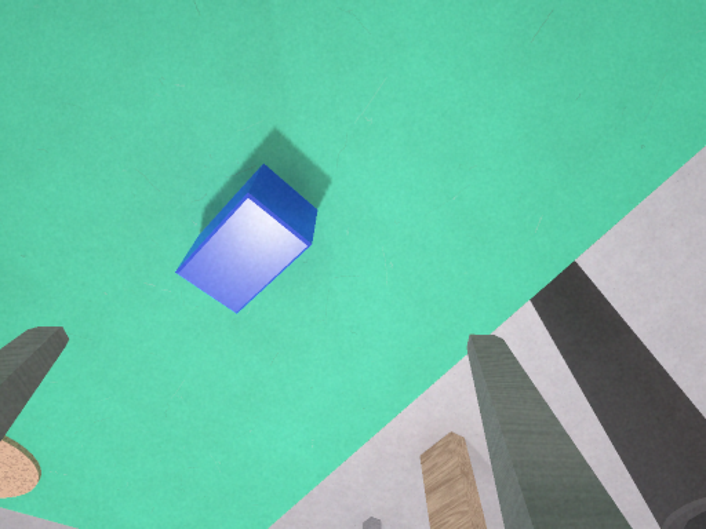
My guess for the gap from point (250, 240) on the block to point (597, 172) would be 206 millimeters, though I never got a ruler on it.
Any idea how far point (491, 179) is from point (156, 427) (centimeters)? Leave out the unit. 30.3
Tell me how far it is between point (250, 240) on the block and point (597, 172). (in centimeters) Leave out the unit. 17.7
